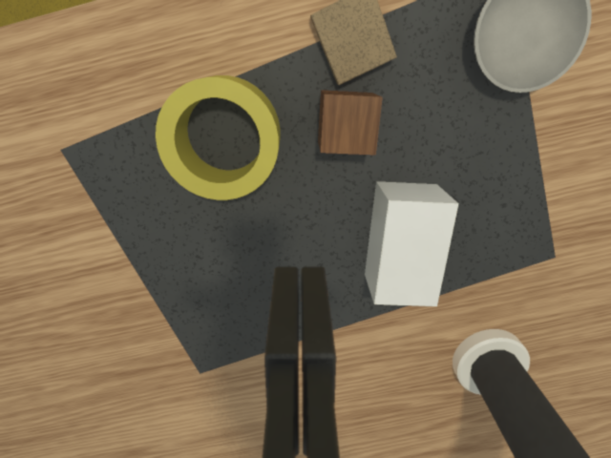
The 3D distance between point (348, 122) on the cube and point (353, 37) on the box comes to 75 mm.
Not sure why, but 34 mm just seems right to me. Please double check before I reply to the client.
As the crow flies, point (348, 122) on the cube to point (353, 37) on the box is 75 mm.
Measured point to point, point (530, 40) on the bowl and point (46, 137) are 473 mm apart.
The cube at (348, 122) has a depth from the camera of 356 mm.
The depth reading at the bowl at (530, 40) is 376 mm.
